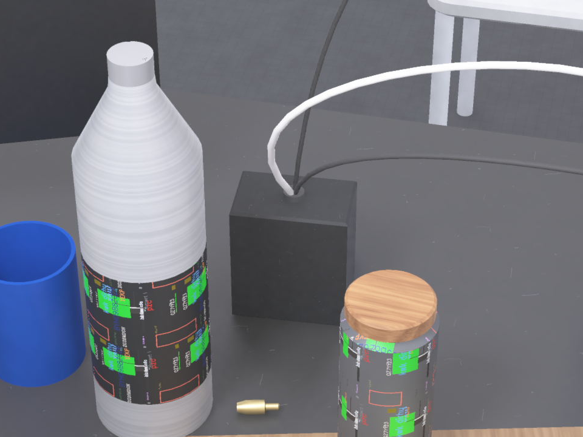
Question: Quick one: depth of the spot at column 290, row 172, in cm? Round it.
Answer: 149 cm

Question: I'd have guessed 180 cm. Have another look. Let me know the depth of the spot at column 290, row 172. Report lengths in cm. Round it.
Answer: 149 cm

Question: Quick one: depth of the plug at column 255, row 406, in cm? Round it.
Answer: 124 cm

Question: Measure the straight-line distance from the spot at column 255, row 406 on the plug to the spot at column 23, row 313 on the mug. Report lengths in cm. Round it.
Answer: 19 cm

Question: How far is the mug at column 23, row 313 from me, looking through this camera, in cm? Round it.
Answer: 123 cm

